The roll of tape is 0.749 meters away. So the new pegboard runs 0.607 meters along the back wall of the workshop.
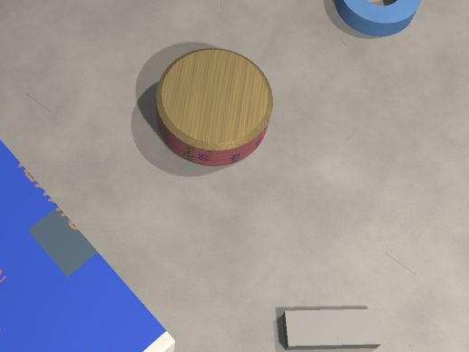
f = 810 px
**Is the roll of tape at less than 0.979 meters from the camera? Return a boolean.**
True

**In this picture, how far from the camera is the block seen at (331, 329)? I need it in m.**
0.618

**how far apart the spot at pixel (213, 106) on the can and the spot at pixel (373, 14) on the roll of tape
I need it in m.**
0.188

